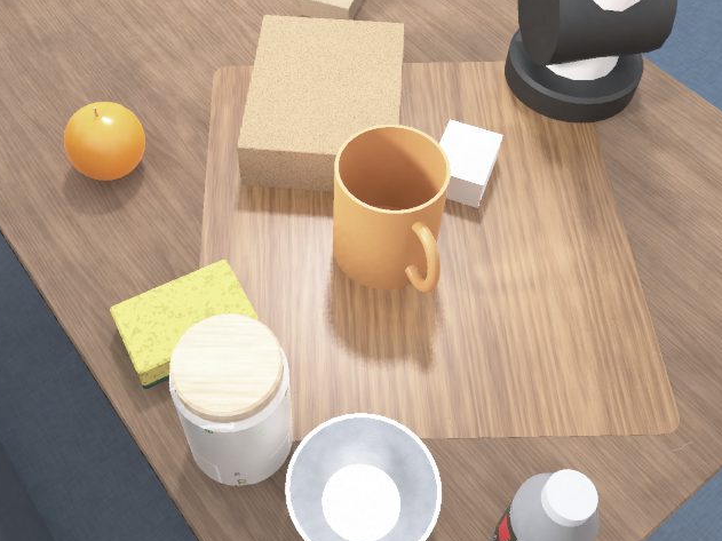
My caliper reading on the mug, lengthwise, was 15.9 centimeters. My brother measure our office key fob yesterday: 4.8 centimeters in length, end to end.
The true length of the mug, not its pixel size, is 15.9 centimeters.
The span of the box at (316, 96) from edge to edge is 16.2 centimeters.
